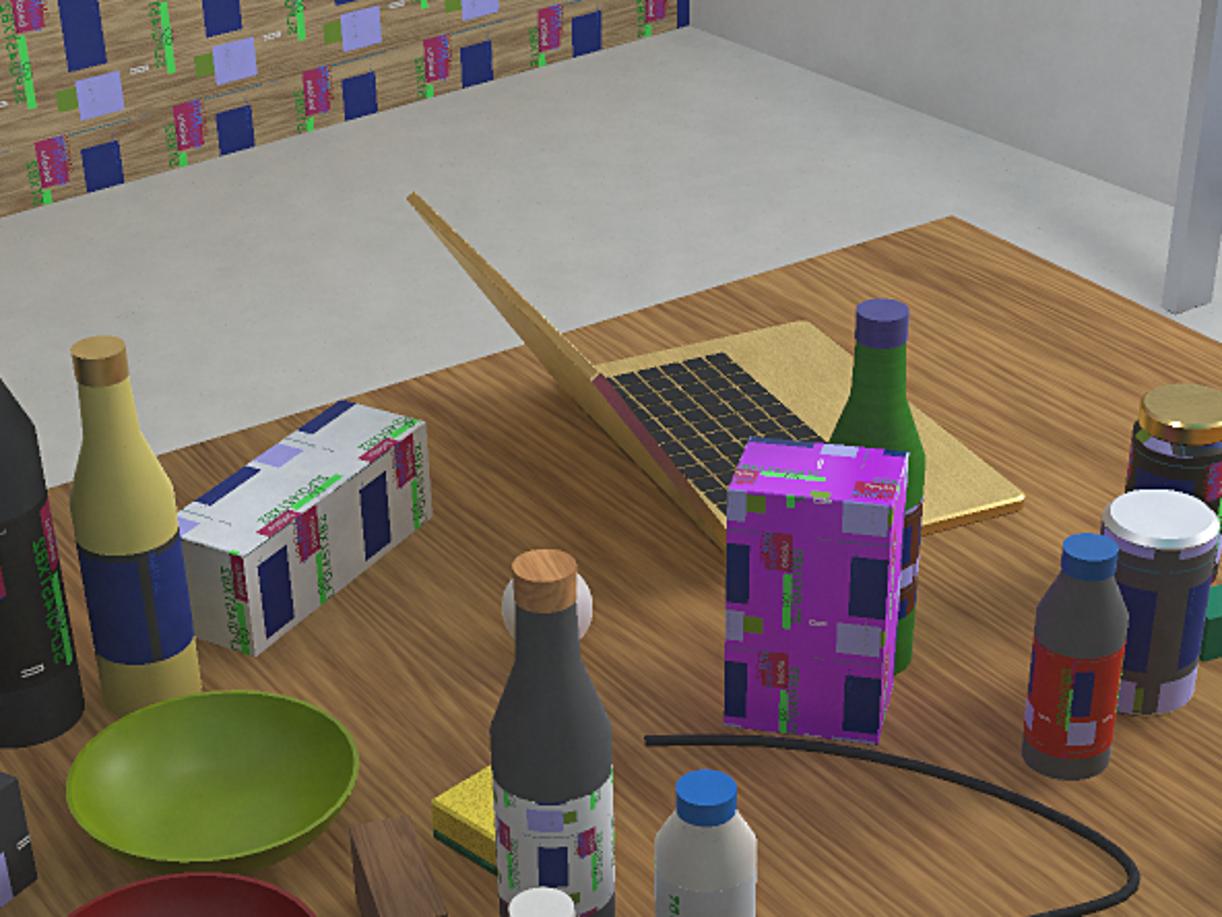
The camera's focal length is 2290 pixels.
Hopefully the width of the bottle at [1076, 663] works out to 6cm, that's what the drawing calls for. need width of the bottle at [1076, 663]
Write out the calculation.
Distance from the camera ≈ 127.4 cm
Endpoints: (1033, 651), (1121, 662)
Apparent size = sqrt((1121 - 1033)^2 + (662 - 651)^2) = 89 px
Physical size = distance from the camera * apparent size / focal length = 127.4 * 89 / 2290 = 5.0 cm
